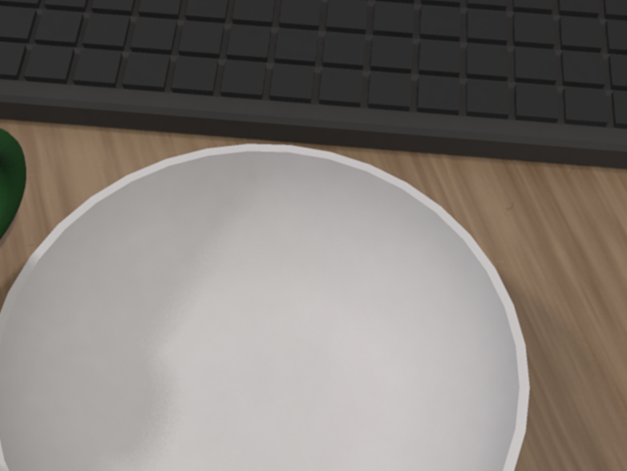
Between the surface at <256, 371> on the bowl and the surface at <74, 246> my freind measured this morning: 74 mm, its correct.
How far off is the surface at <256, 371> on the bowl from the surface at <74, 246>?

74 mm

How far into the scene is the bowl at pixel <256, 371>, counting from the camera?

367 mm

